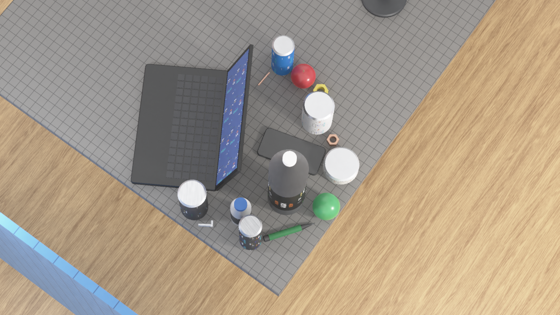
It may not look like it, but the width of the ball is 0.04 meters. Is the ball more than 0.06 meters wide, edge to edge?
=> no
